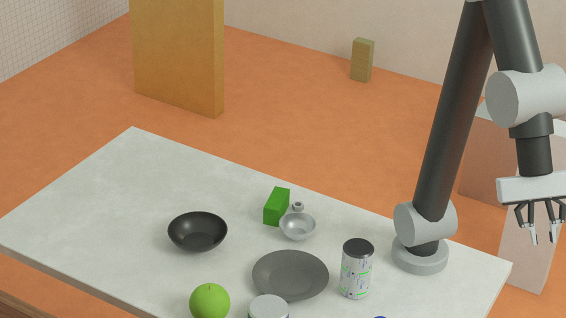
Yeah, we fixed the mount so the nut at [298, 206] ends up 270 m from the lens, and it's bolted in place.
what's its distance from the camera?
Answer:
About 2.08 m, going by the photo. Is 270 m a typo?
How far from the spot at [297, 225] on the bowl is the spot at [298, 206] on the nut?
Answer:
0.07 m.
